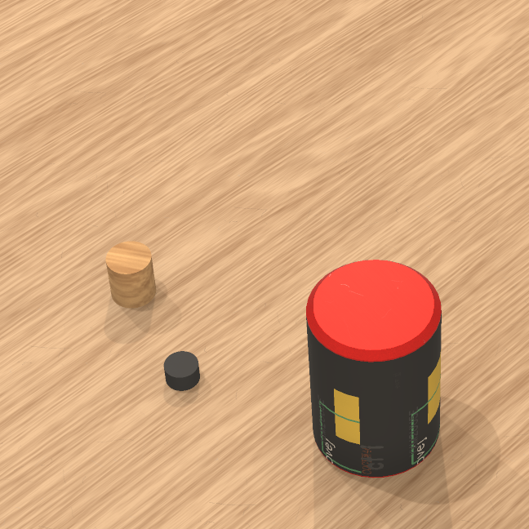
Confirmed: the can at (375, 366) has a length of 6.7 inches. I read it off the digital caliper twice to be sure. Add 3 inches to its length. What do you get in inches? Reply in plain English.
That would be 9.7 inches.
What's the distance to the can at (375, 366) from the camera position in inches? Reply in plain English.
The depth is 52.2 inches.
